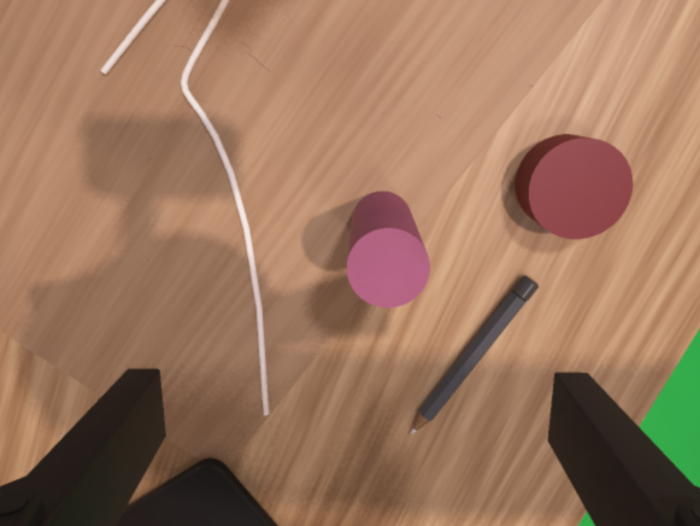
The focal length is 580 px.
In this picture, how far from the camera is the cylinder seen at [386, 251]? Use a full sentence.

The z-distance from the camera to the cylinder seen at [386, 251] is 20 centimetres.

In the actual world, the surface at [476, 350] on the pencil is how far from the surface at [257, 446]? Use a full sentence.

From the surface at [476, 350] on the pencil to the surface at [257, 446] it is 13 centimetres.

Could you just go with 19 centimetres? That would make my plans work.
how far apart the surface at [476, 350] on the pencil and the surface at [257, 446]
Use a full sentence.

The Euclidean distance from the surface at [476, 350] on the pencil to the surface at [257, 446] measures 13 centimetres.

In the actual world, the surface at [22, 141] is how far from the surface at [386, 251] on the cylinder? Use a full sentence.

Between the surface at [386, 251] on the cylinder and the surface at [22, 141], the distance is 19 centimetres.

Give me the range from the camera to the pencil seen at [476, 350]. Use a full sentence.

The pencil seen at [476, 350] has a depth from the camera of 28 centimetres.

